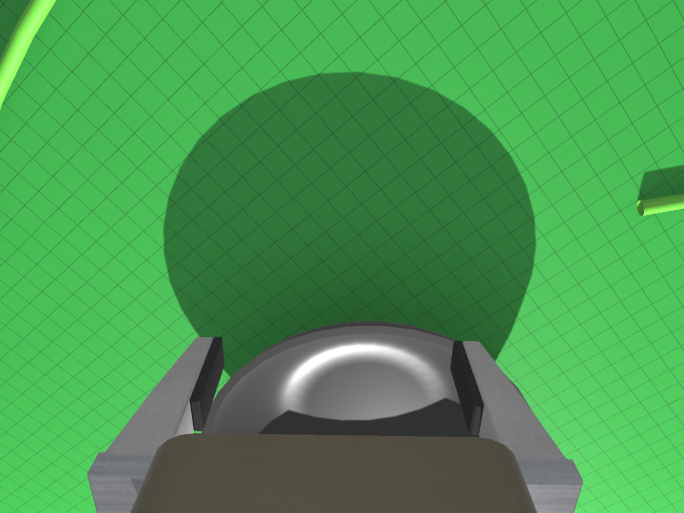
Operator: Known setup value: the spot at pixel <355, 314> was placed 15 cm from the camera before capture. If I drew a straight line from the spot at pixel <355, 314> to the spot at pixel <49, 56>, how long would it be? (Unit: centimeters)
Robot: 9.8
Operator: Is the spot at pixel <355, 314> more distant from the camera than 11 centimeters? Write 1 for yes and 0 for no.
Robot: 1
